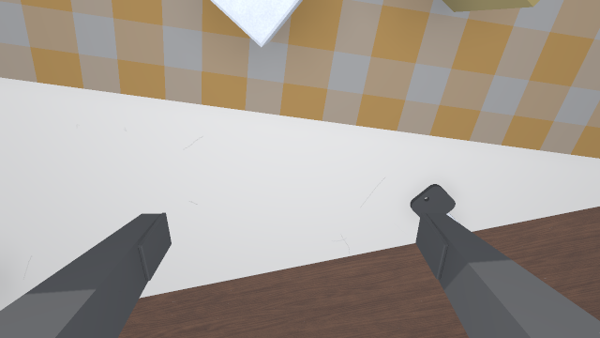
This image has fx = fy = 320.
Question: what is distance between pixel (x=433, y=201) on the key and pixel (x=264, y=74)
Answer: 15.8 centimeters

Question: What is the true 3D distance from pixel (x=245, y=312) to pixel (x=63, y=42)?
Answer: 164 centimeters

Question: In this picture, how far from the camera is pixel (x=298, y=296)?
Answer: 157.1 centimeters

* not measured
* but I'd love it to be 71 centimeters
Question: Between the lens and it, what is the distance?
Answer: 157.1 centimeters

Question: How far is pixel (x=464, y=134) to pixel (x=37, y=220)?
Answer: 33.6 centimeters

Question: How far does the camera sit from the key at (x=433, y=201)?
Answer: 24.4 centimeters

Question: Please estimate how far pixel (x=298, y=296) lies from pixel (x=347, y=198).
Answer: 145.9 centimeters

